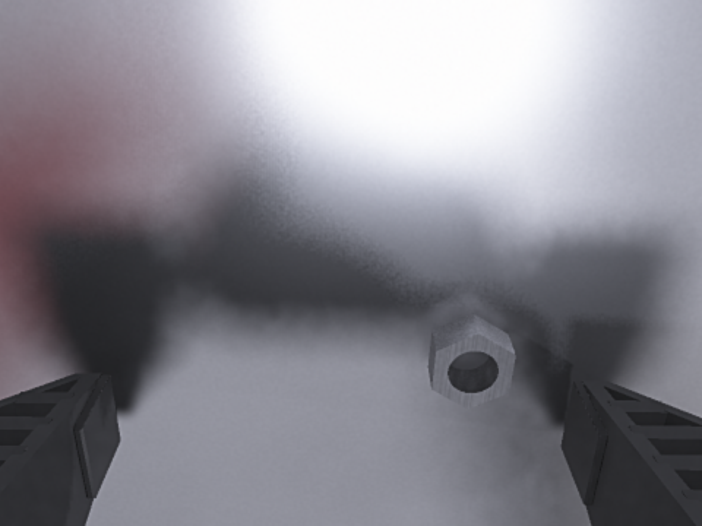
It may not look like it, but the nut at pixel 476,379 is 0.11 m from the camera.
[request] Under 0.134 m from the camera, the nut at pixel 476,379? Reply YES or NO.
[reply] YES
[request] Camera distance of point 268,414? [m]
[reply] 0.117 m from the camera.
